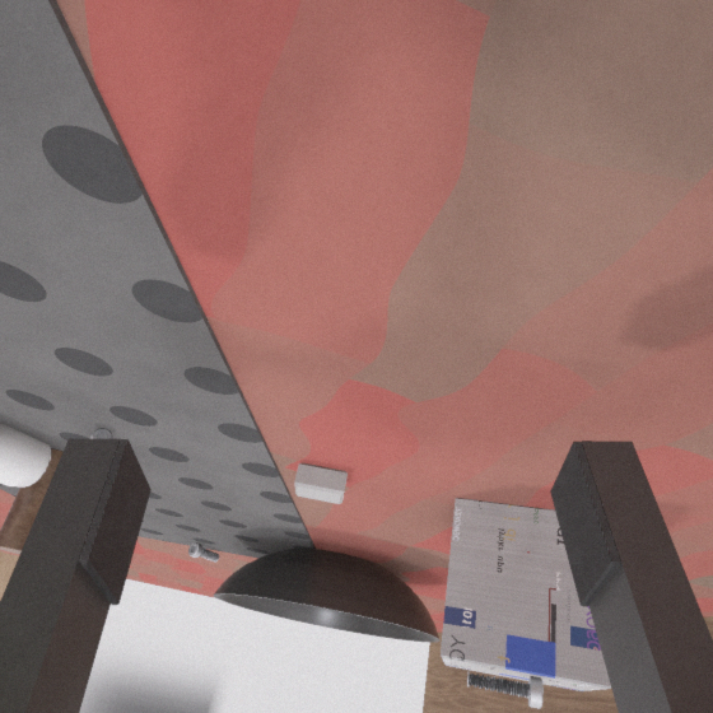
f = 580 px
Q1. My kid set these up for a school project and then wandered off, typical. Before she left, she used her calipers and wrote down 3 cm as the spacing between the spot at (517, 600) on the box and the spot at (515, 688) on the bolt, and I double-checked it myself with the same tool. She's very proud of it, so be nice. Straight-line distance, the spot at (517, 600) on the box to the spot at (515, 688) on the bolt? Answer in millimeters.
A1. 30mm

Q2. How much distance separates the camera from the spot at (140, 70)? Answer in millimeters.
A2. ~86mm

